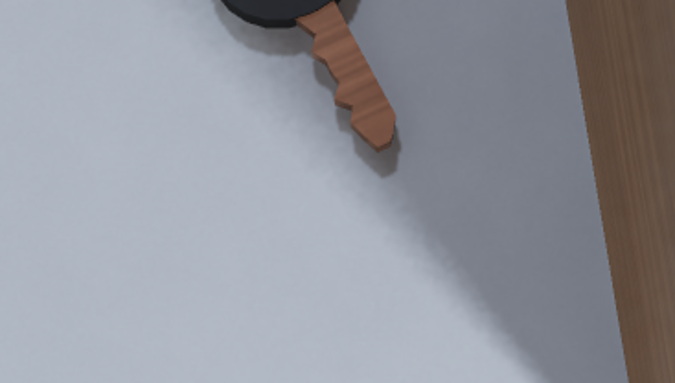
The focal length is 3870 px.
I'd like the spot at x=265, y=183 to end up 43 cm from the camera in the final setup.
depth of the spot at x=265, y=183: 52 cm
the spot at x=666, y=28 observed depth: 41 cm
